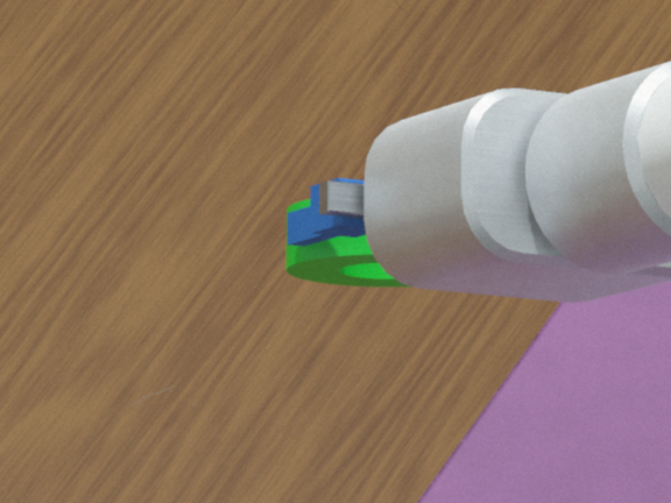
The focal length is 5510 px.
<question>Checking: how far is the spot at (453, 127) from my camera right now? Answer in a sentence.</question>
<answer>The depth at the spot at (453, 127) is 1.59 metres.</answer>
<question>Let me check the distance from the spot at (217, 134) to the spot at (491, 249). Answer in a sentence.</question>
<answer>The Euclidean distance from the spot at (217, 134) to the spot at (491, 249) measures 1.3 metres.</answer>
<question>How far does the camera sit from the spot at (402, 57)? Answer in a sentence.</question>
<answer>The depth at the spot at (402, 57) is 2.91 metres.</answer>
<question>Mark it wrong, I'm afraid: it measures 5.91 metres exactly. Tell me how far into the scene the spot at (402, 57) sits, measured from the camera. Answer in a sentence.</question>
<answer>The z-distance from the camera to the spot at (402, 57) is 5.91 metres.</answer>
